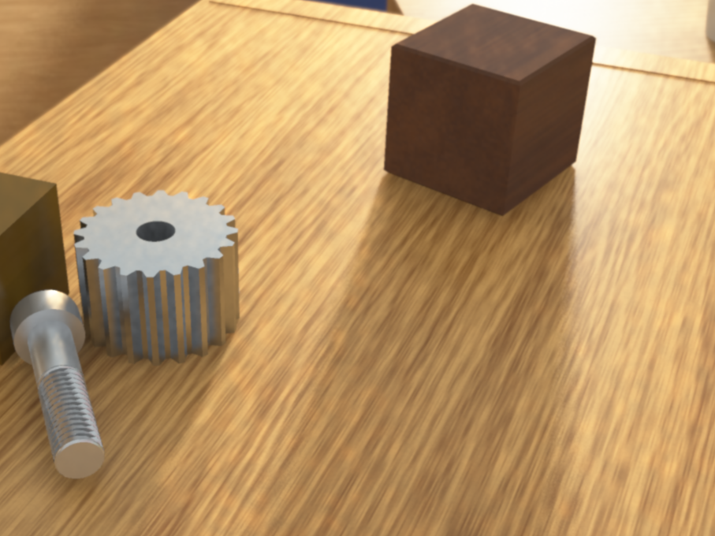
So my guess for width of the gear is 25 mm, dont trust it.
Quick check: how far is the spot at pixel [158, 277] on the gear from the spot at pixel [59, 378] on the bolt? 31 mm
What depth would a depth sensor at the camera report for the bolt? 236 mm
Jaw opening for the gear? 35 mm
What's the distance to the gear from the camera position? 248 mm
